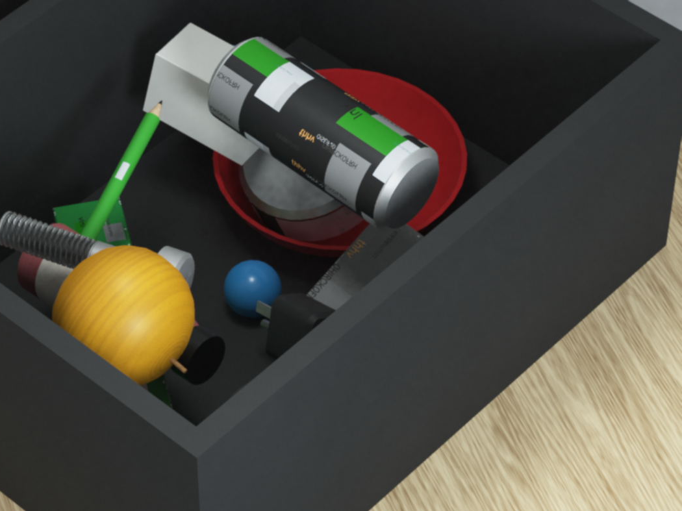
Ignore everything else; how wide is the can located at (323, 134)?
Roughly 0.05 metres
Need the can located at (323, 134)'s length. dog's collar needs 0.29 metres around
Roughly 0.14 metres
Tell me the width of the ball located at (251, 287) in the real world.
Roughly 0.03 metres
